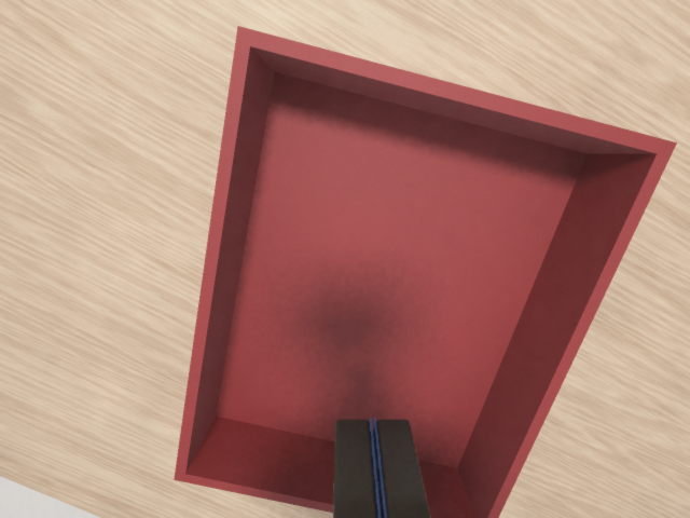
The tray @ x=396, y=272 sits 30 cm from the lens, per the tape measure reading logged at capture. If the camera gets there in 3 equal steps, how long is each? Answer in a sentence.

That comes to 10 cm.

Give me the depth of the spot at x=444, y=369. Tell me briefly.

32.4 cm from the camera.

